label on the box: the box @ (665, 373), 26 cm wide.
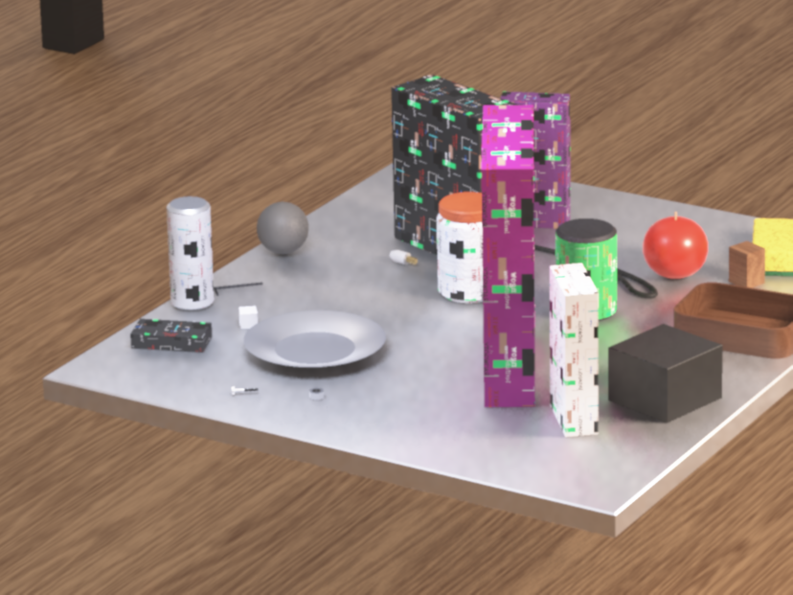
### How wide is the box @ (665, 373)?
26 cm.

